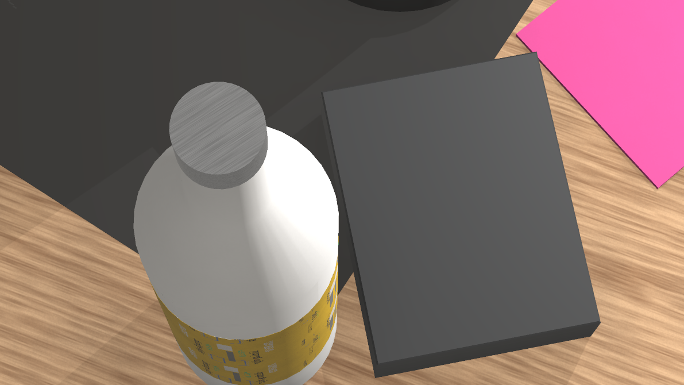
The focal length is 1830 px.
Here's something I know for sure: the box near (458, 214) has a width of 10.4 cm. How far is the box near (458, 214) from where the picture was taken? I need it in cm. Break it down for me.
Actual span ≈ 10.4 cm, as given
Edge pixels: (346, 236), (569, 190)
Apparent span = √((569 − 346)² + (236 − 190)²) = 228 px
Depth = focal length × actual span ÷ apparent span = 1830 × 10.4 ÷ 228 = 83.5 cm
